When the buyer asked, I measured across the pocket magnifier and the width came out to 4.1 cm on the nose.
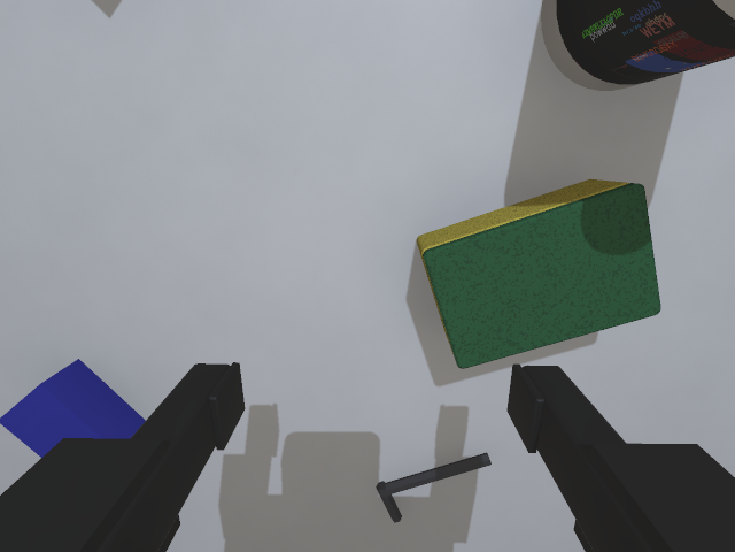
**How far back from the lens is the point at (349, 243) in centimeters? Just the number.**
19.3

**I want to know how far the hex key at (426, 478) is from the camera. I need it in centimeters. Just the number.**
22.7

